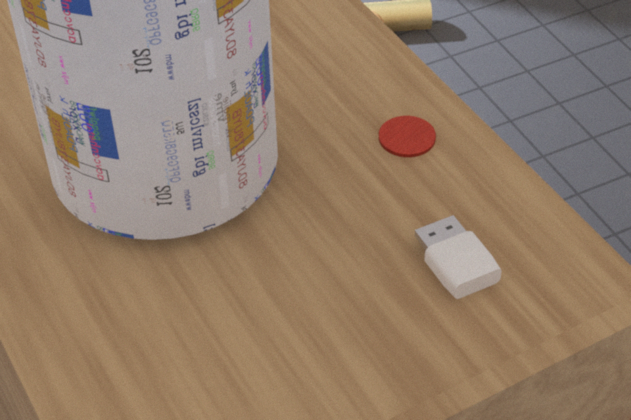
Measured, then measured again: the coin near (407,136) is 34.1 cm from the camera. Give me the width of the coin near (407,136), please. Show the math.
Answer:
Distance ≈ 34.1 cm (given)
Edge pixels: (378, 136), (435, 136)
Apparent size = 435 − 378 = 57 px
Focal length ≈ 1210 px
Physical size = distance × apparent size / focal length = 34.1 × 57 / 1210 = 1.6 cm
